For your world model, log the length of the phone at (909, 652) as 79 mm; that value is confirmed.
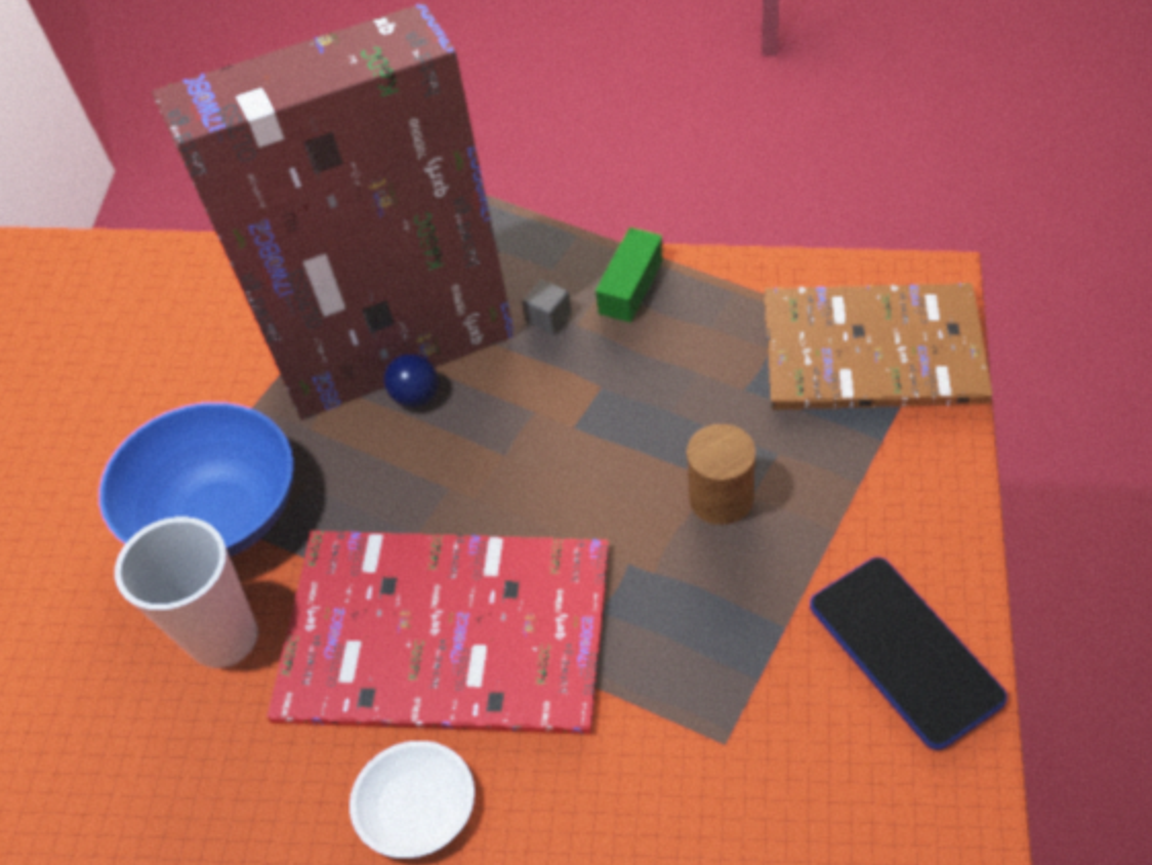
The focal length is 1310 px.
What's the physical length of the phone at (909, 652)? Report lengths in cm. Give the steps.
Actual span ≈ 7.9 cm (from the question)
So the length is 7.9 cm.
